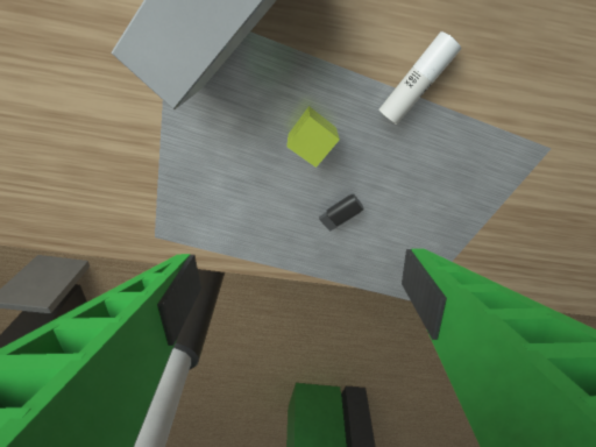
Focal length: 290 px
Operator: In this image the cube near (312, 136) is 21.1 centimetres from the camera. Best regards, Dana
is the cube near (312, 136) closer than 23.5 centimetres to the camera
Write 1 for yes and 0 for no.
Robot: 1
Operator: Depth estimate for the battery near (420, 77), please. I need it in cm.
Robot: 19.7 centimetres.
